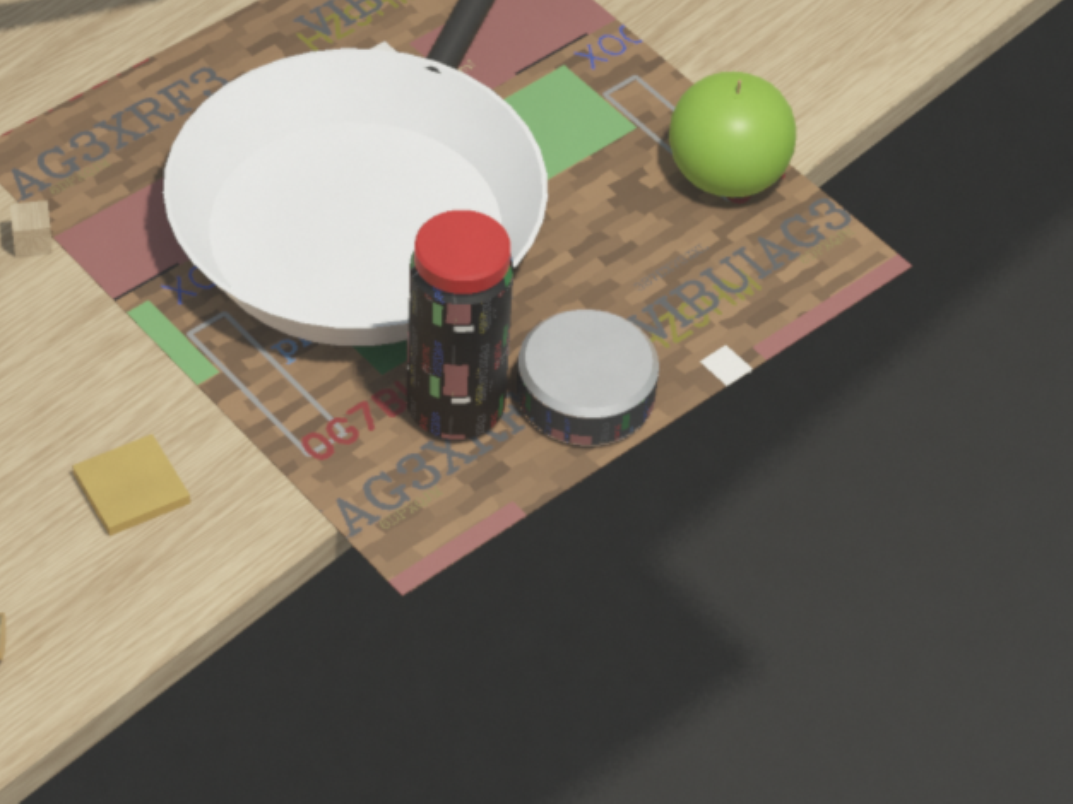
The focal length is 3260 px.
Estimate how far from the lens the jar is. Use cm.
188
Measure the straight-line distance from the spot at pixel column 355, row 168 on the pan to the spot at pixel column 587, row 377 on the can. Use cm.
25
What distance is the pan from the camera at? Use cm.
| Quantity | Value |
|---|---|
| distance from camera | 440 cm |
440
